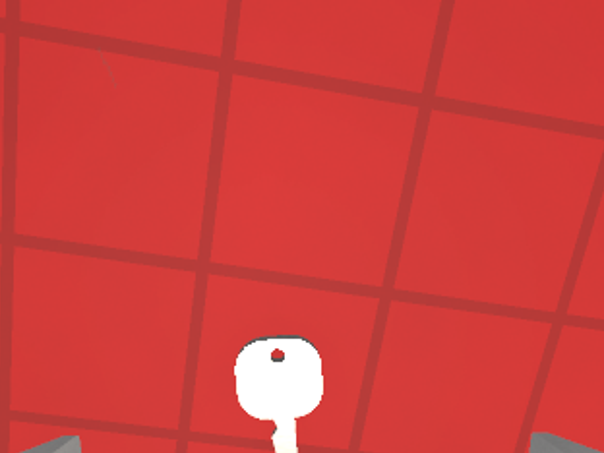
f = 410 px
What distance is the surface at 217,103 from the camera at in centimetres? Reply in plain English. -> It's 9.8 cm away.
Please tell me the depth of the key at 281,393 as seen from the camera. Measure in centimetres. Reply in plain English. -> Looks like 10.2 cm.
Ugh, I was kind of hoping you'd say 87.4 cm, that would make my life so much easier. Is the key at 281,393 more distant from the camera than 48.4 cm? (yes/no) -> no
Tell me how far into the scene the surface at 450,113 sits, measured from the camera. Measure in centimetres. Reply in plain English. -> The surface at 450,113 sits about 10.2 cm away.
